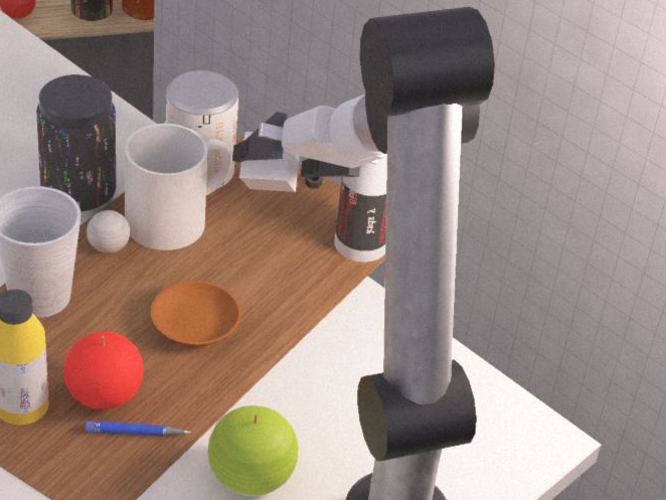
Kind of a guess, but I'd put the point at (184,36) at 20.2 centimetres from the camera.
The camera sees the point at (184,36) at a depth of 225 centimetres.
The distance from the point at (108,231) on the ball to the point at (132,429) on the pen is 23.6 centimetres.
